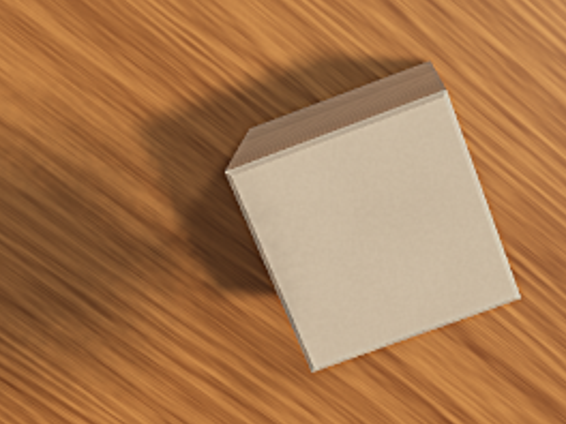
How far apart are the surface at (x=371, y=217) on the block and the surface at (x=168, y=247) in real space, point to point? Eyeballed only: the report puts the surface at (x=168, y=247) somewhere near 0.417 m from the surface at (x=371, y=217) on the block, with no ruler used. 0.069 m
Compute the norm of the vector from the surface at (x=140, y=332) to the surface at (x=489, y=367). 0.087 m
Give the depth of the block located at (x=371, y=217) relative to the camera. 0.184 m
